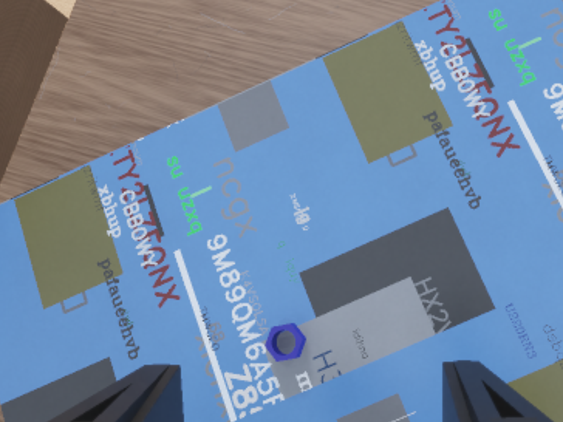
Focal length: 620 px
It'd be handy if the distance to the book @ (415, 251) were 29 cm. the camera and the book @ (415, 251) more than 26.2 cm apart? no
